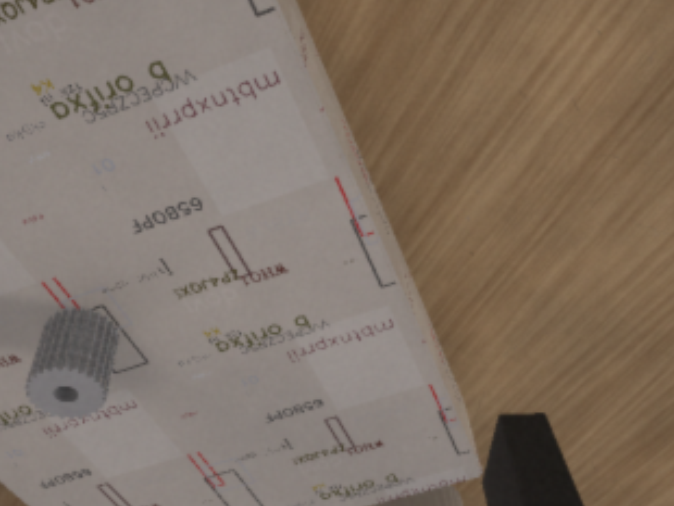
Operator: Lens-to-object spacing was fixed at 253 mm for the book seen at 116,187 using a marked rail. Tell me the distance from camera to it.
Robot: 253 mm
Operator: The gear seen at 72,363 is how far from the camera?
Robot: 266 mm
